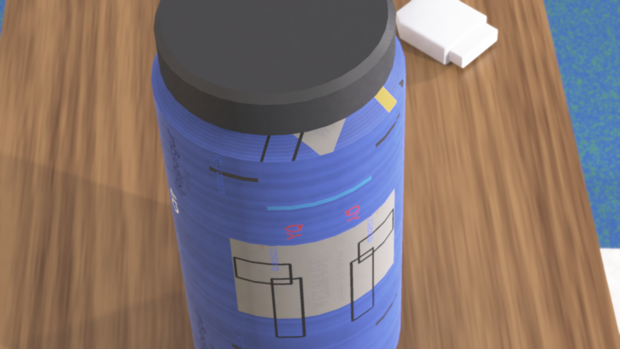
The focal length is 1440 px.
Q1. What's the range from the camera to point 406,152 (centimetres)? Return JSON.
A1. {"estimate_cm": 53.4}

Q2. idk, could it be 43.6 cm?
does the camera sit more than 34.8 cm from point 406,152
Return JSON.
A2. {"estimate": true}

